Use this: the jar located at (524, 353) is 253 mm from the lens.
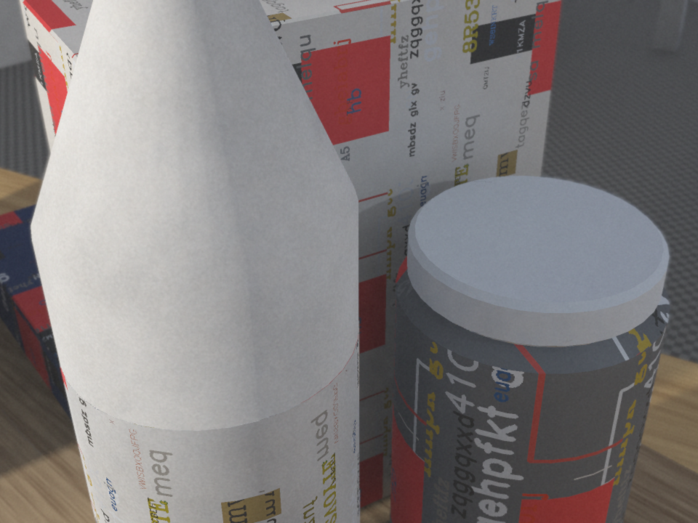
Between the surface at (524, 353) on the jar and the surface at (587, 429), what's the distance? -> 33 mm
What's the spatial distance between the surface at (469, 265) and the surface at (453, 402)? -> 41 mm
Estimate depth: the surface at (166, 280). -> 185 mm
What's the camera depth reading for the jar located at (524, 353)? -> 253 mm
